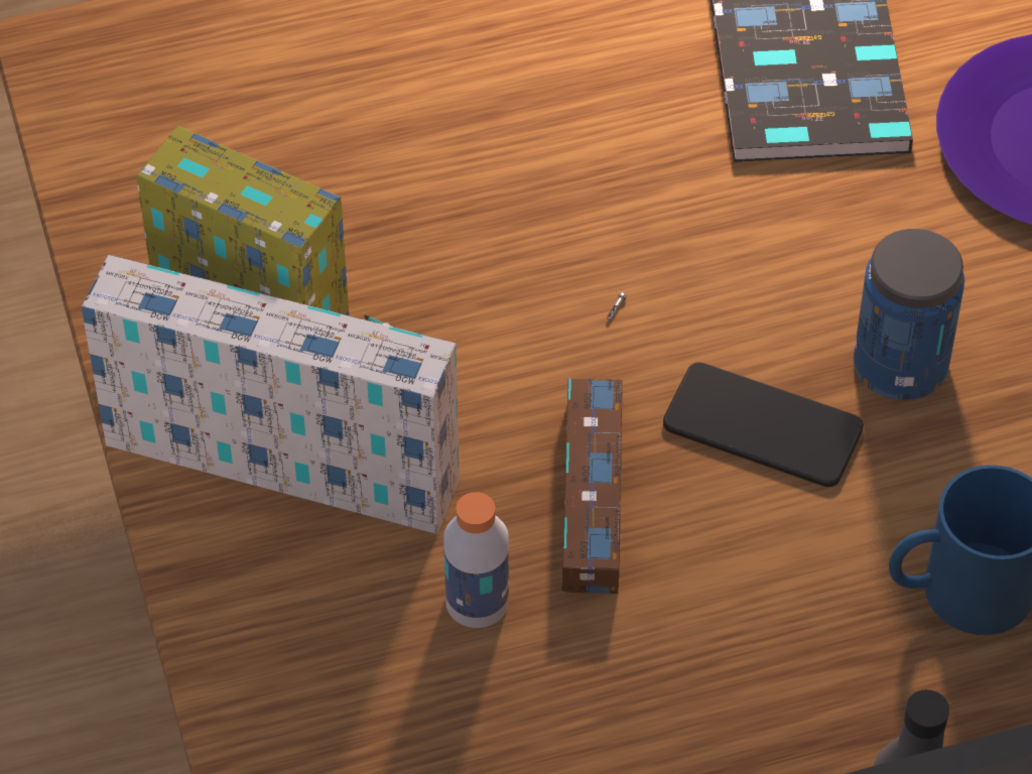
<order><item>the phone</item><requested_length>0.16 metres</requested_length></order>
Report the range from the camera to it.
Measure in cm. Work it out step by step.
True size: about 15.7 cm
Edges: (675, 393), (851, 454)
Size in pixels = sqrt((851 - 675)^2 + (454 - 393)^2) = 186 px
Focal length: about 3110 px
Depth = focal length * true size / size in pixels = 3110 * 15.7 / 186 = 262.5 cm
